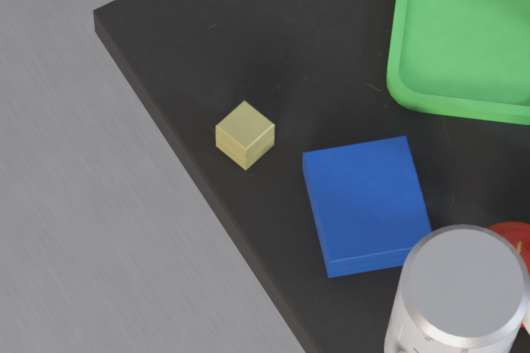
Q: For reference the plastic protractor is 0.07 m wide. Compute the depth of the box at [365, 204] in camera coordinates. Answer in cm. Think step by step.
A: Physical size ≈ 6.9 cm
Endpoints: (314, 218), (421, 192)
Apparent size = √((421 − 314)² + (218 − 192)²) = 110 px
Focal length ≈ 2300 px
Depth = focal length × physical size / apparent size = 2300 × 6.9 / 110 = 144.3 cm
